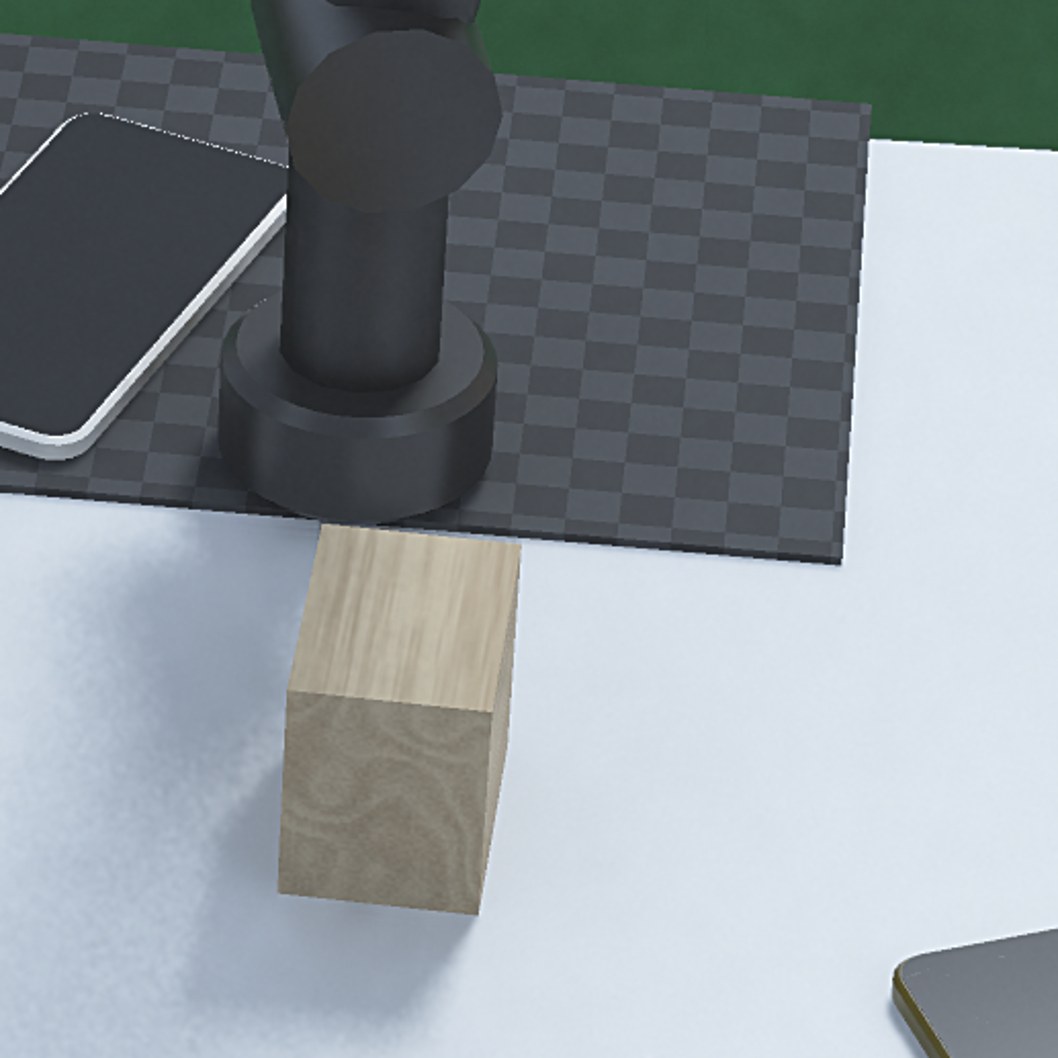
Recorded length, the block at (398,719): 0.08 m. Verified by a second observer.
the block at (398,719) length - 0.08 m
